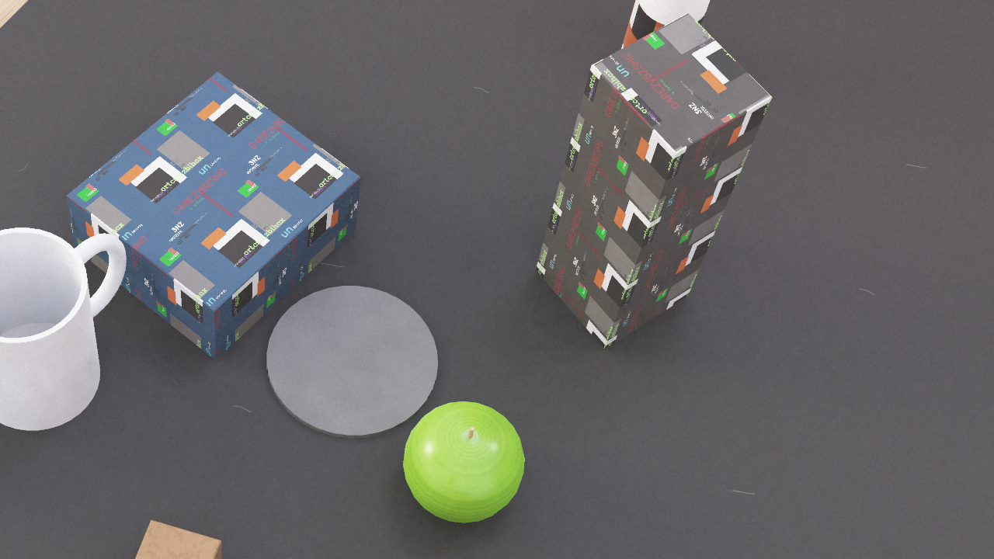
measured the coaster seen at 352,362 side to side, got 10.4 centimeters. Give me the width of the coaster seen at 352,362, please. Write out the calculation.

Real span ≈ 10.4 cm (given)
There's nothing to calculate: the width is 10.4 cm.
